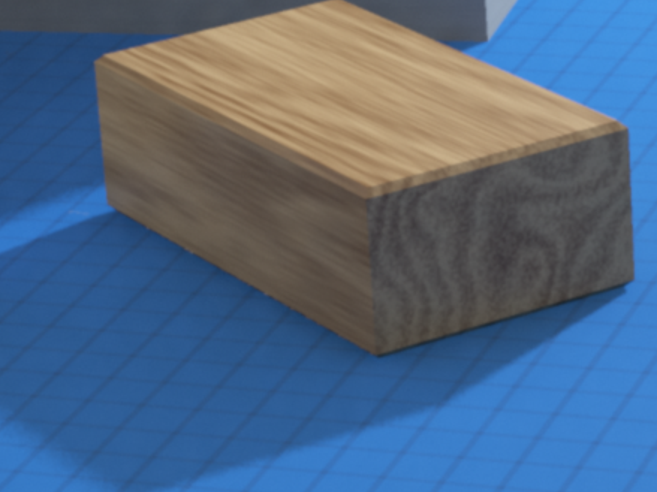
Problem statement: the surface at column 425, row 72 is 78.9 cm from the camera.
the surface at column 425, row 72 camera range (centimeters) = 78.9
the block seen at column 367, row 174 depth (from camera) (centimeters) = 73.8
